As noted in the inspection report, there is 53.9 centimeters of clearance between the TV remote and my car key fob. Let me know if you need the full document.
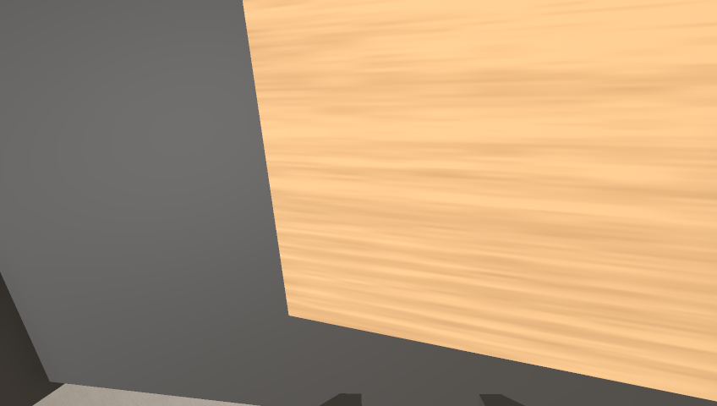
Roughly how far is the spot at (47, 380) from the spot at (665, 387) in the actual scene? 58.2 centimeters or so.
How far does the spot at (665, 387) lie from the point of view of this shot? 27.2 centimeters.
